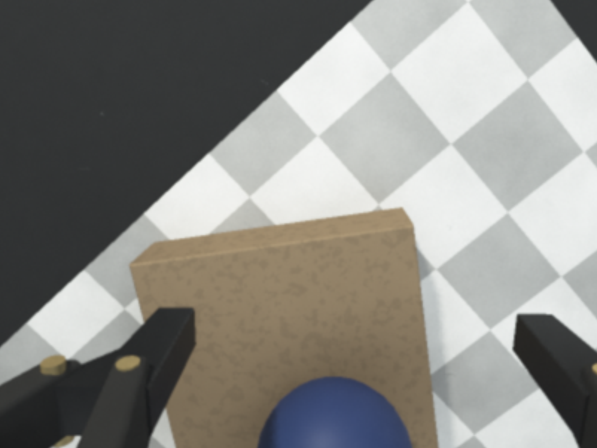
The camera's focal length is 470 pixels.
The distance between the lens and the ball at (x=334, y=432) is 15 cm.
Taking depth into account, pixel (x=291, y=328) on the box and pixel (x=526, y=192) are 12 cm apart.
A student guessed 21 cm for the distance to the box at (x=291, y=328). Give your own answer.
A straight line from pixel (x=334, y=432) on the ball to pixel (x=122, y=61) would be 16 cm long.
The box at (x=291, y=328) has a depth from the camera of 19 cm.
